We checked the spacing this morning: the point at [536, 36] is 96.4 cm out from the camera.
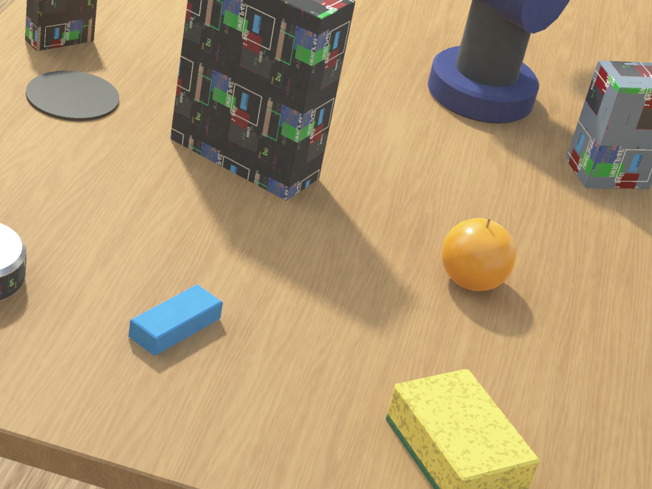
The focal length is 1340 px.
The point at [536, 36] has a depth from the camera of 96.4 cm.
